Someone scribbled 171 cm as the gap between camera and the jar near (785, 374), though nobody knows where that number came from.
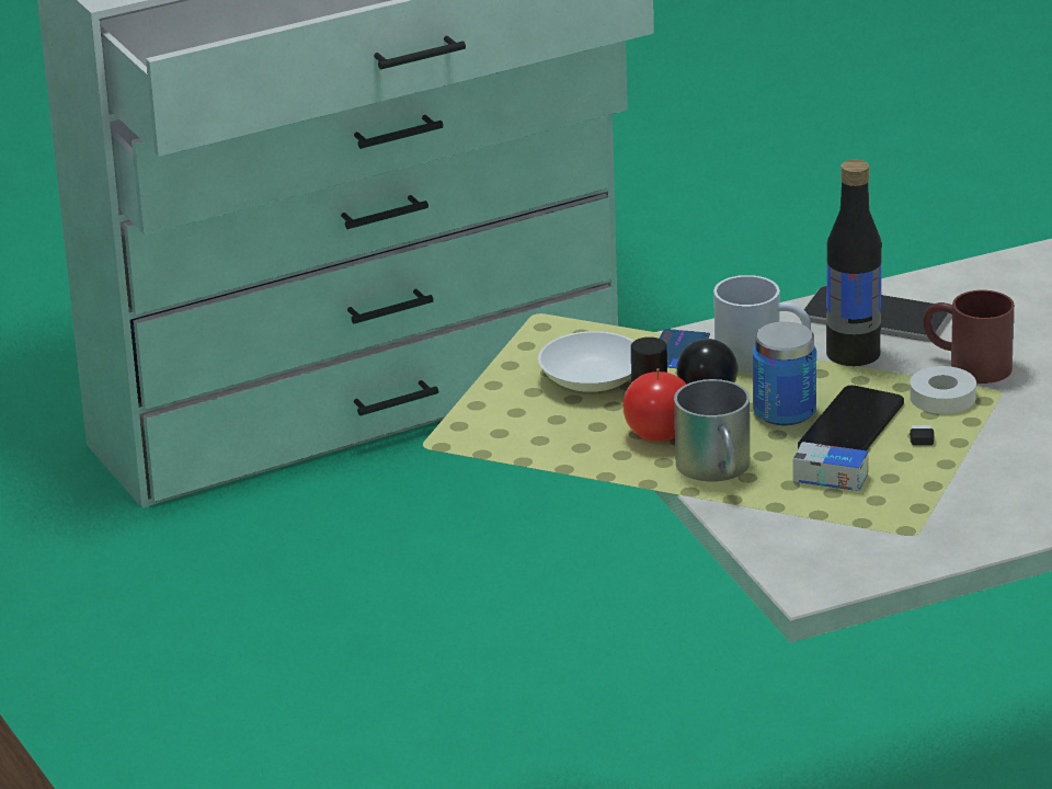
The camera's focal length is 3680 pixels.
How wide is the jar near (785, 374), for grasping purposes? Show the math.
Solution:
Distance ≈ 391.9 cm
Edges: (753, 373), (815, 373)
Apparent span = 815 - 753 = 62 px
Real span = distance × apparent span / focal length = 391.9 × 62 / 3680 = 6.6 cm
